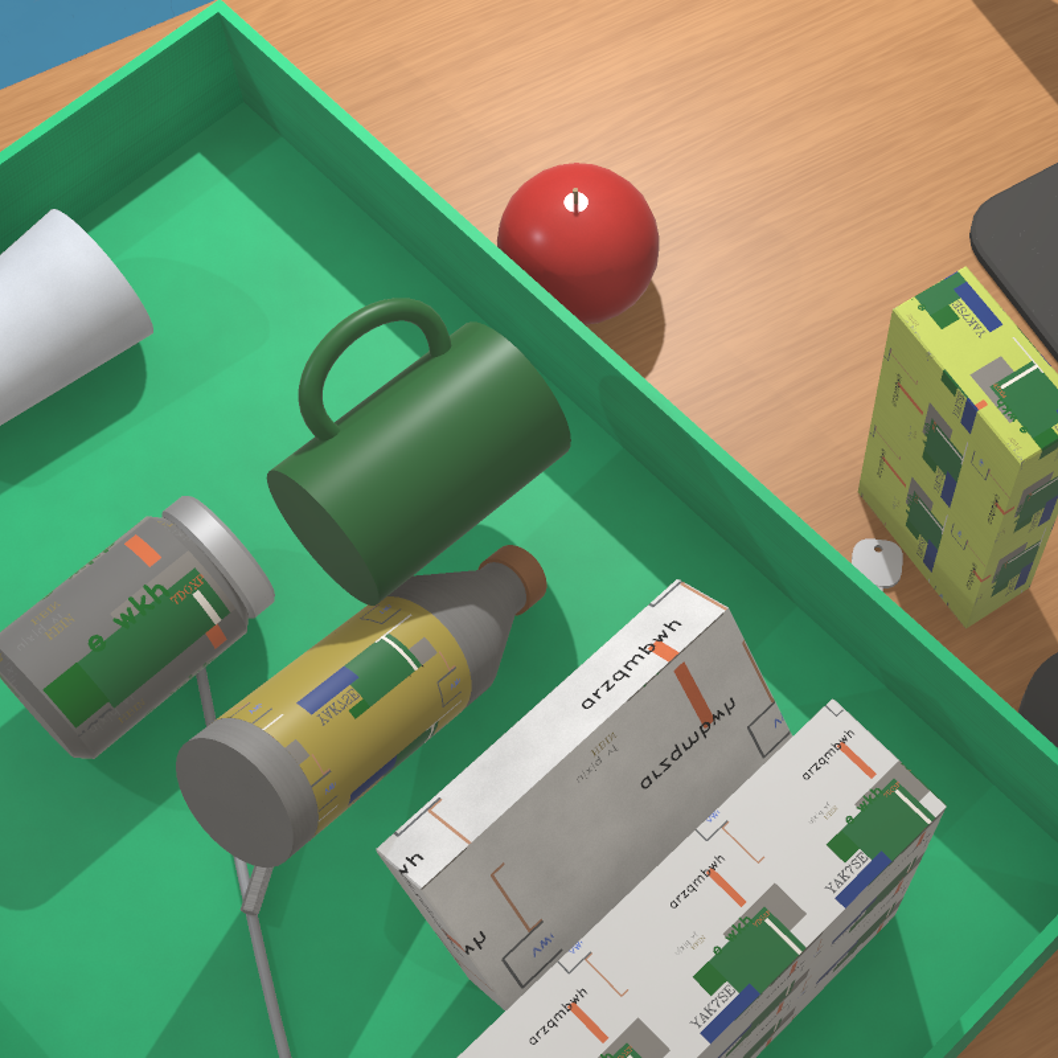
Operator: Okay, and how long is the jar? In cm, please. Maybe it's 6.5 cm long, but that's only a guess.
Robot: 11.1 cm.
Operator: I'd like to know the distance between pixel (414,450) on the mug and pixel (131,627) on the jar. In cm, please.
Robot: 14.5 cm.
